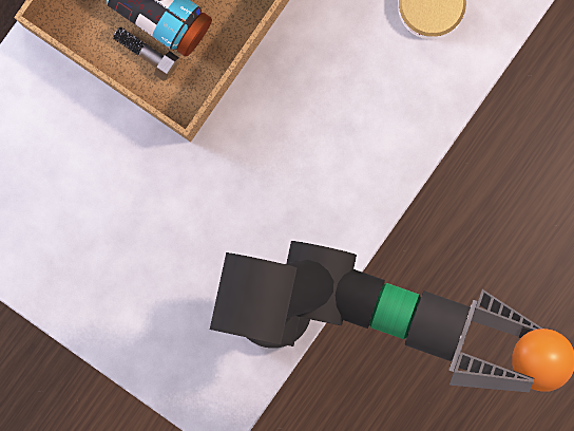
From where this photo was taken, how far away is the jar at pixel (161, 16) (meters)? about 2.73 metres
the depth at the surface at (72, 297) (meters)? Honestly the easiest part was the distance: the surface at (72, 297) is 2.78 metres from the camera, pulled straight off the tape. 2.78 metres
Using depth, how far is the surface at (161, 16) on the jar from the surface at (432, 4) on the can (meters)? about 0.34 metres
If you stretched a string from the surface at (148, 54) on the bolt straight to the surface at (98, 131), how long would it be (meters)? about 0.12 metres
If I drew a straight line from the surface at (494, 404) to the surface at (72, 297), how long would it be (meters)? about 1.02 metres
